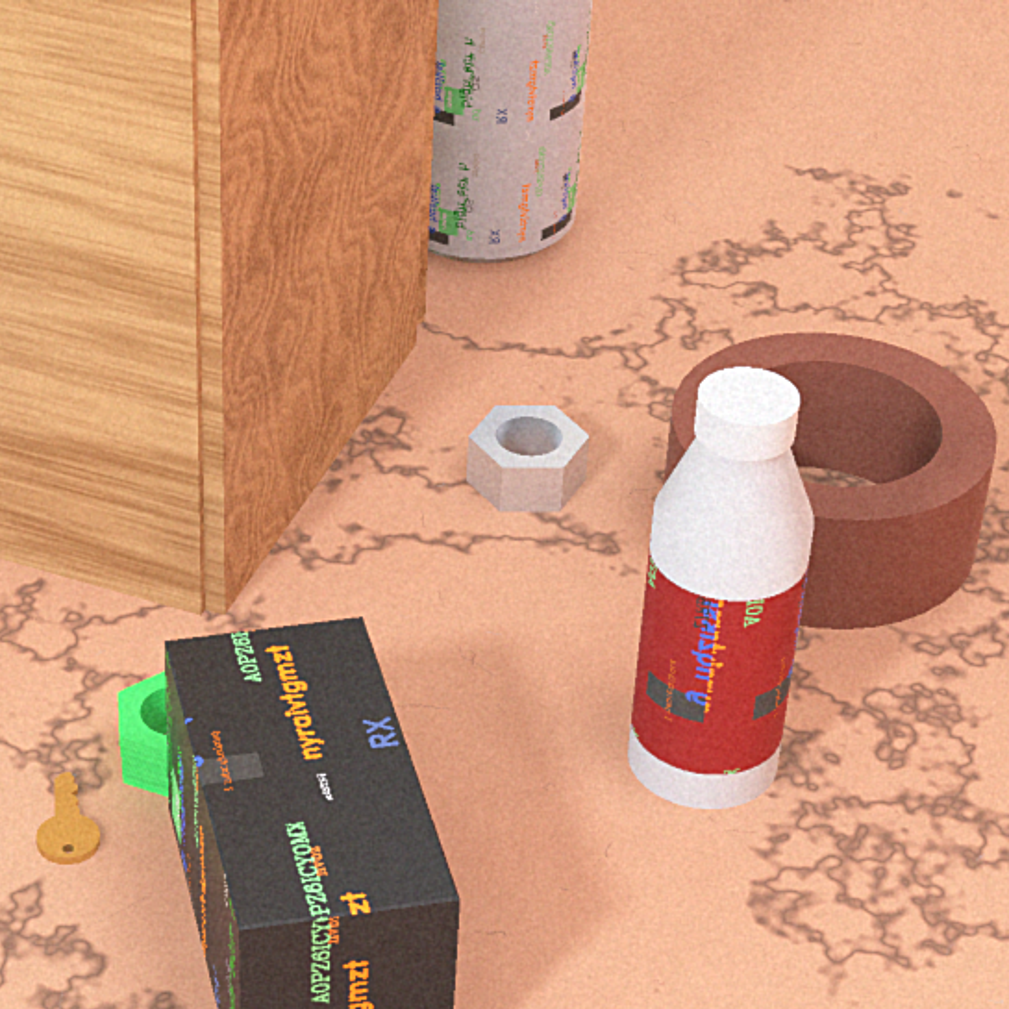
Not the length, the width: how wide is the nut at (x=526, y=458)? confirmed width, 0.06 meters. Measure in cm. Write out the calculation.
Physical size: about 6.0 cm (from the question)
So the width is 6.0 cm.
